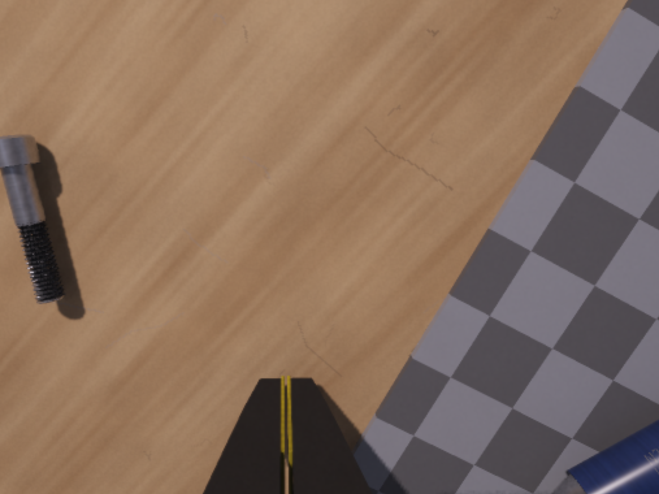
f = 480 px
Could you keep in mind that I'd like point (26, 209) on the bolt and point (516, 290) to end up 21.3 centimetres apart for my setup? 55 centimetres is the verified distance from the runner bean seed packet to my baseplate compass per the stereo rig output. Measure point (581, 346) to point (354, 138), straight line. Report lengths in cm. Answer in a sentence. The straight-line distance between point (581, 346) and point (354, 138) is 9.3 centimetres.
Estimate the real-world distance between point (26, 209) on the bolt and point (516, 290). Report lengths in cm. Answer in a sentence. Taking depth into account, point (26, 209) on the bolt and point (516, 290) are 14 centimetres apart.
